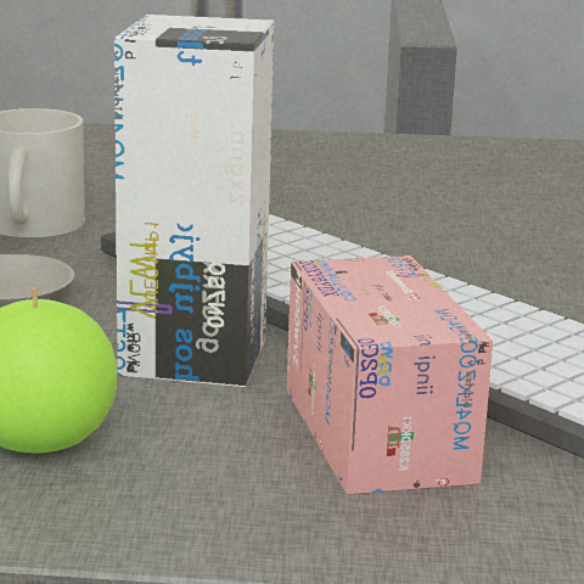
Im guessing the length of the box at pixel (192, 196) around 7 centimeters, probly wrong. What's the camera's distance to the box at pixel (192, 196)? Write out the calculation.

Real size ≈ 20.5 cm
Opposite edges: (184, 380), (195, 17)
Size in pixels = √((195 - 184)² + (380 - 17)²) = 363 px
Focal length ≈ 1460 px
Depth = focal length · real size / size in pixels = 1460 · 20.5 / 363 = 82.5 cm
